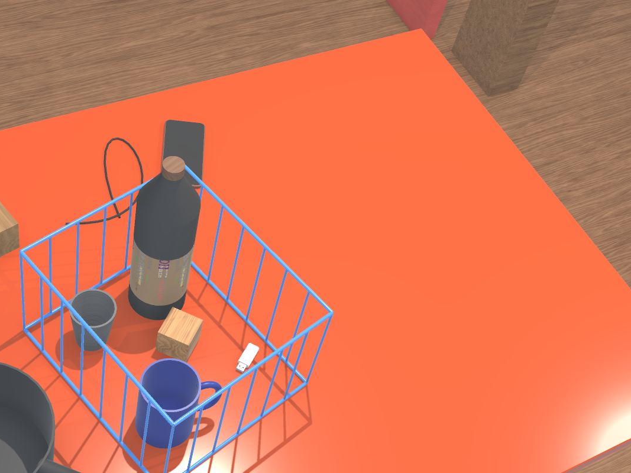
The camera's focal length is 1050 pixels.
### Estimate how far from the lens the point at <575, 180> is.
approximately 3.14 metres

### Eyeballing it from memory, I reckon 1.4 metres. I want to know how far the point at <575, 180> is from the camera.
approximately 3.14 metres

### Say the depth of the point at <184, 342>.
approximately 1.53 metres

